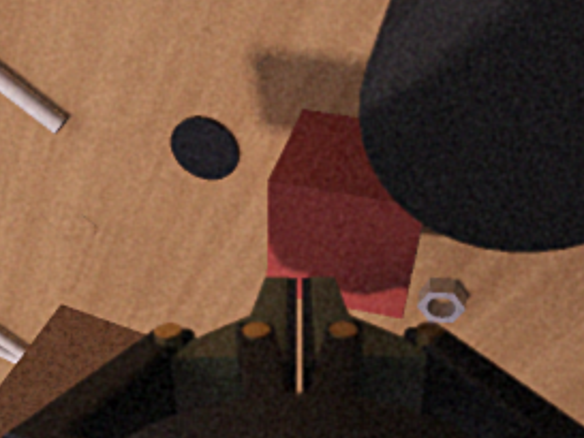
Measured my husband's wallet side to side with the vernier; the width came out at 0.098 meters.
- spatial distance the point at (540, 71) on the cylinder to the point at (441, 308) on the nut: 0.117 meters.
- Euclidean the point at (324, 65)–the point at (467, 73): 0.069 meters.
